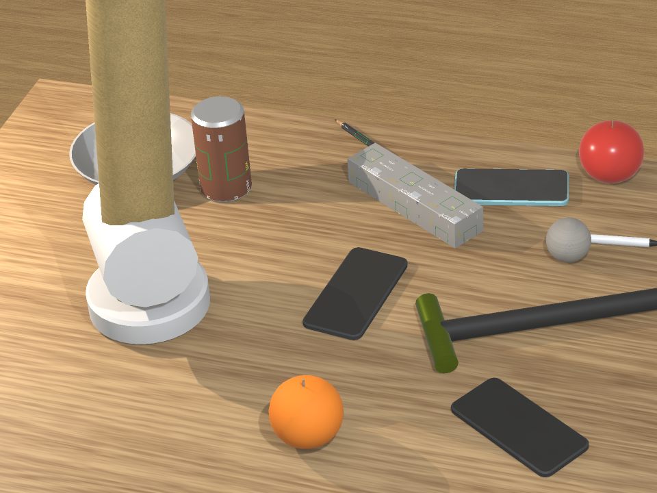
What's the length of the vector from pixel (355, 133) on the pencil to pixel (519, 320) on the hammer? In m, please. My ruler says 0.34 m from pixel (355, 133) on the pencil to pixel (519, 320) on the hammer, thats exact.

0.34 m

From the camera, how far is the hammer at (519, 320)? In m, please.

1.62 m

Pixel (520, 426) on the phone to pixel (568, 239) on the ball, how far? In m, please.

0.22 m

